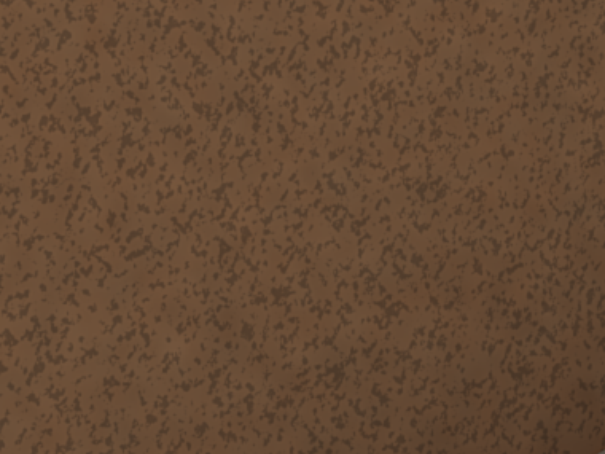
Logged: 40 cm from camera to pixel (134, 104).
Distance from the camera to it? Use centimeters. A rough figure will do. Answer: 40
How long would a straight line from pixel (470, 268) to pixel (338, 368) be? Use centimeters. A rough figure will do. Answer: 2
